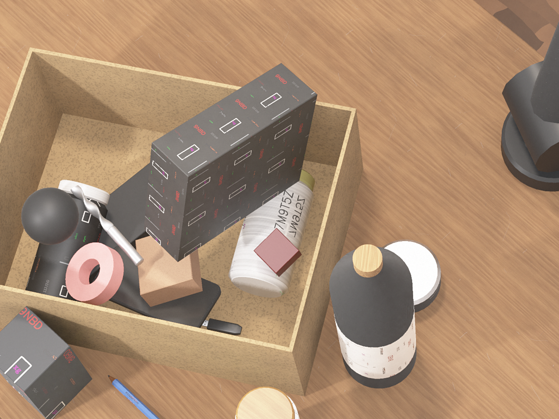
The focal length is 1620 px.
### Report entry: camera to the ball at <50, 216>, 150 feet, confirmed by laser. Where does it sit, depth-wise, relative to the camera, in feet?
That 150 feet doesn't fit this picture. I'd estimate 6.1 feet.

